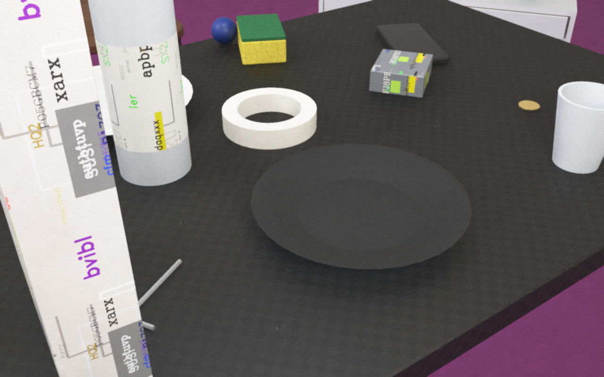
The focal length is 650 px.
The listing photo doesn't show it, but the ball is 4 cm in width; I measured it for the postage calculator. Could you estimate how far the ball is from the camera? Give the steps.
True span = 4.0 cm, as given
Opposite edges: (214, 21), (233, 39)
Span in pixels = √((233 − 214)² + (39 − 21)²) = 26 px
Distance from the camera = focal length × true span ÷ span in pixels = 650 × 4.0 ÷ 26 = 100.0 cm
